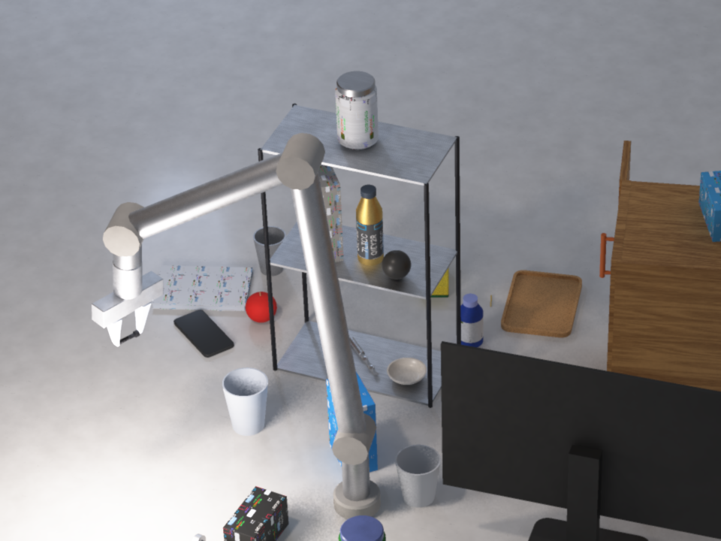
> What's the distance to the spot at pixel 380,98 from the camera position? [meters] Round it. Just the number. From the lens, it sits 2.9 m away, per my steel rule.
2.9
